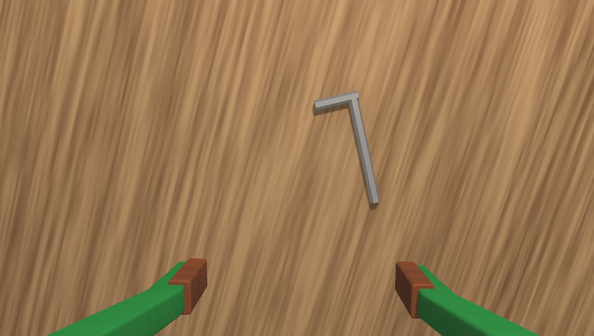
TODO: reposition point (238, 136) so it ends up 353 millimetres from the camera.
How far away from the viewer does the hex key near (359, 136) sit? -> Roughly 263 millimetres from the viewpoint.
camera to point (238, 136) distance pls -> About 268 millimetres from the camera.
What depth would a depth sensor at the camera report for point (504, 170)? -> Its depth is about 273 millimetres.
